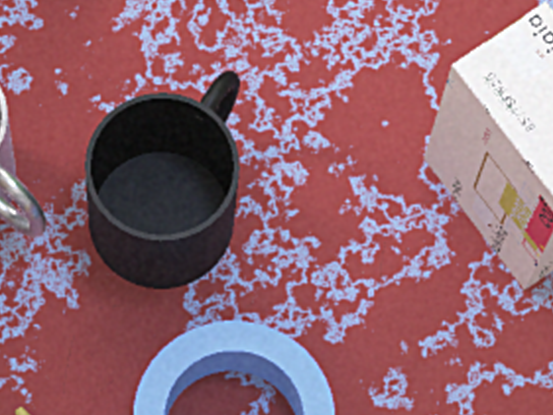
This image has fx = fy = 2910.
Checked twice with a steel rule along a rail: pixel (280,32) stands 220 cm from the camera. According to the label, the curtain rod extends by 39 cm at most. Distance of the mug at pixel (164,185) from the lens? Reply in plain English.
Depth: 216 cm.

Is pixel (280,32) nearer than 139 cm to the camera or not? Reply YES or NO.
NO.

